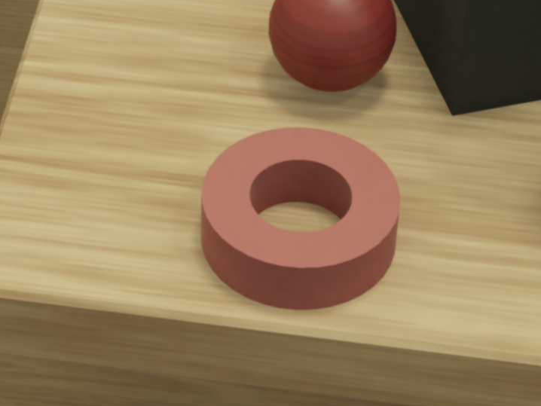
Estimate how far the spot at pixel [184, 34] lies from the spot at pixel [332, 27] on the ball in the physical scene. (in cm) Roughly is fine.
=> around 7 cm
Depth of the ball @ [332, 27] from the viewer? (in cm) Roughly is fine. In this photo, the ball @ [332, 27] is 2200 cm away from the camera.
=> Roughly 75 cm. The 2200 cm figure must have the wrong number or unit.
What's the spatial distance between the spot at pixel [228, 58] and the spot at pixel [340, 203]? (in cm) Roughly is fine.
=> around 8 cm
